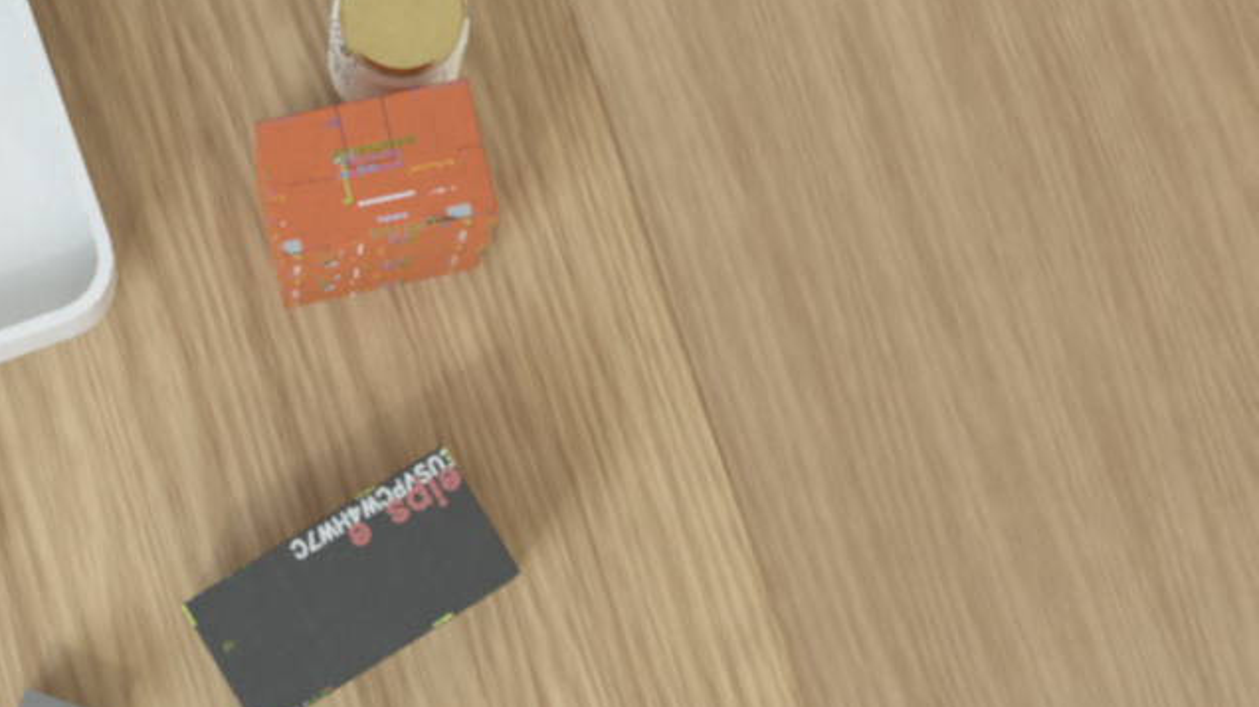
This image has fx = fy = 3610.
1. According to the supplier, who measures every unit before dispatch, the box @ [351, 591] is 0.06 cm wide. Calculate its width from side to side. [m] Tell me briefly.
I think there's been a mix-up: it looks like 0.06 metres, not 0.06 cm.
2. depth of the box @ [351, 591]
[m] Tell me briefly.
Roughly 1.56 metres from the viewpoint.
